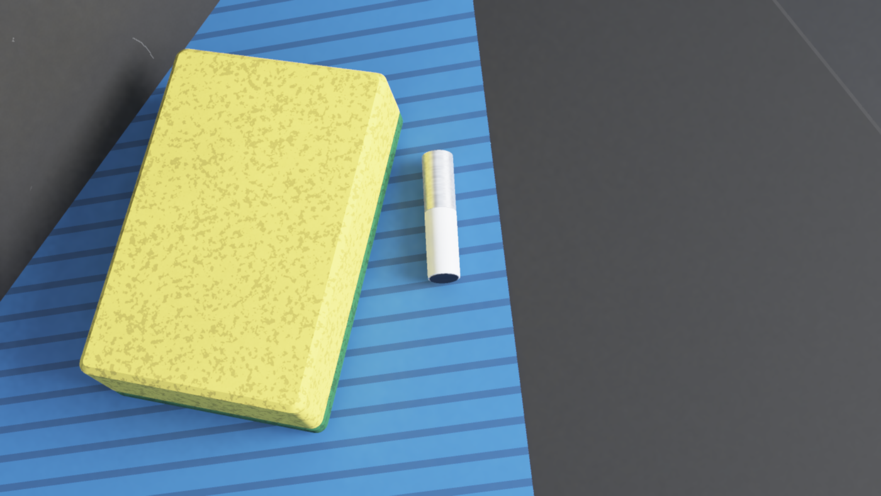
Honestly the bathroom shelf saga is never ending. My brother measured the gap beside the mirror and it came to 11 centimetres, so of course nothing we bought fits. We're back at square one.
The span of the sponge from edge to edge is 7.9 centimetres.
